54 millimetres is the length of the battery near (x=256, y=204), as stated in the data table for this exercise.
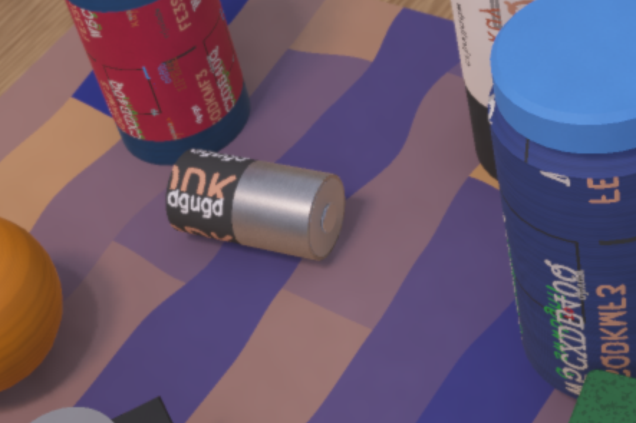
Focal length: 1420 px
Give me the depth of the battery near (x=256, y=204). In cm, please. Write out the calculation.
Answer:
Real size = 5.4 cm (from the question)
Edge pixels: (167, 185), (341, 220)
Apparent size = √((341 − 167)² + (220 − 185)²) = 177 px
Depth = focal length × real size ÷ apparent size = 1420 × 5.4 ÷ 177 = 43.3 cm
